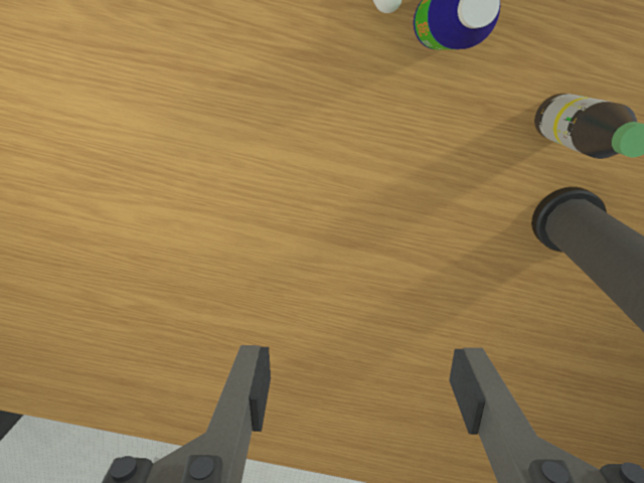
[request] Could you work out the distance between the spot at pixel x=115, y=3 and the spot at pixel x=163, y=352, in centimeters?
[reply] 52.6 cm
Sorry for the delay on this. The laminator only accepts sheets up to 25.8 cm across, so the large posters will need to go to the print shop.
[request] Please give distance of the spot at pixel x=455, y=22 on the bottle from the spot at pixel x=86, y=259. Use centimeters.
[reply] 60.3 cm
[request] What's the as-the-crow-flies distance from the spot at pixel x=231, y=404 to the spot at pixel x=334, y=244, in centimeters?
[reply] 51.5 cm
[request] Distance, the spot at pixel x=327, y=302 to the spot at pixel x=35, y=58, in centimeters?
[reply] 51.3 cm
